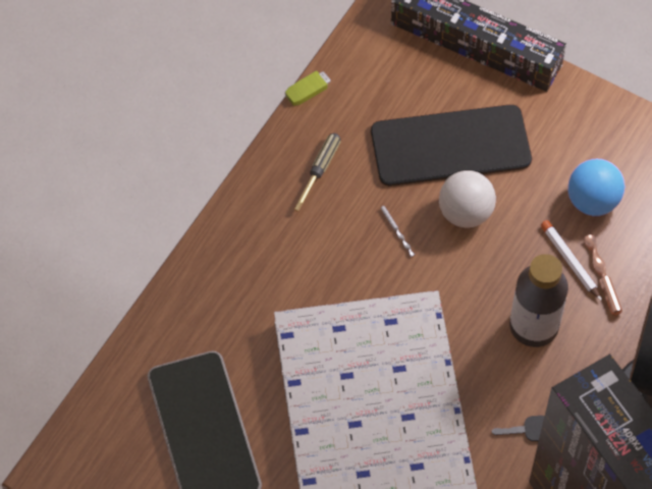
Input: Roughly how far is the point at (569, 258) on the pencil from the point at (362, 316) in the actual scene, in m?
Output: 0.22 m
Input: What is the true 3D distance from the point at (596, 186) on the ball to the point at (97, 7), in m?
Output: 1.34 m
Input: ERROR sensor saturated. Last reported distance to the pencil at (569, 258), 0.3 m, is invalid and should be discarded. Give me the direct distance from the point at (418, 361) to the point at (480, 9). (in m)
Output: 0.4 m
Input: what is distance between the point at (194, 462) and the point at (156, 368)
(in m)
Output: 0.11 m
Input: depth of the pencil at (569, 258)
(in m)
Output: 1.95 m
